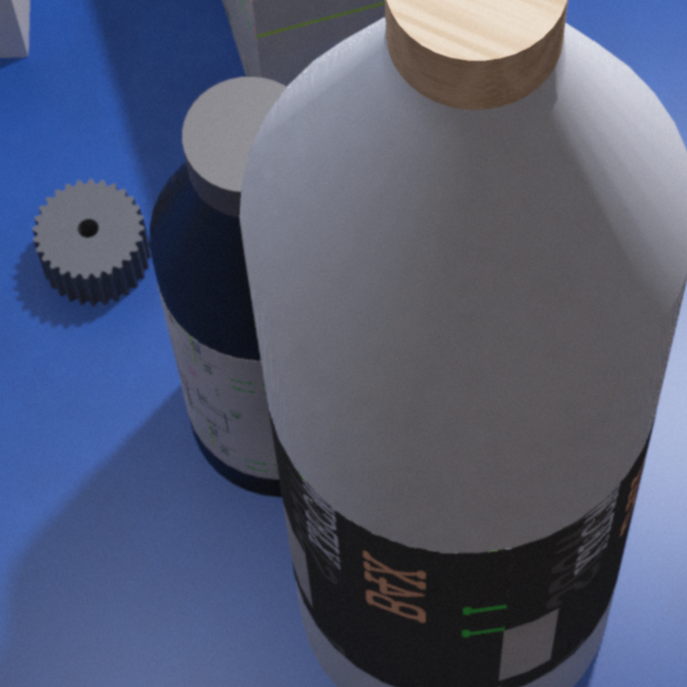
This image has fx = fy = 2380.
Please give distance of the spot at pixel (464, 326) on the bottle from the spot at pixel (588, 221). 2.9 cm.
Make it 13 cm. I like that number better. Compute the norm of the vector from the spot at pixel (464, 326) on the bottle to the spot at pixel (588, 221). 2.9 cm.
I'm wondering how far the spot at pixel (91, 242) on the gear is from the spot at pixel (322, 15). 9.7 cm.
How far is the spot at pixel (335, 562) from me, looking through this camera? 55 cm.
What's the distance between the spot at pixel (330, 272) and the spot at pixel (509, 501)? 7.7 cm.
